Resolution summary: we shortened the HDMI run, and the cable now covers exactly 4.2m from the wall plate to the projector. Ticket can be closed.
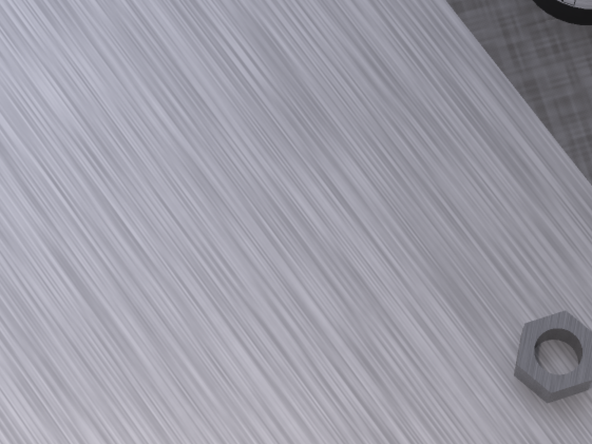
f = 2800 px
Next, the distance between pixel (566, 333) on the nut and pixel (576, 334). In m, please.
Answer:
0.005
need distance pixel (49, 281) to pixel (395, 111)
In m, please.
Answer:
0.136
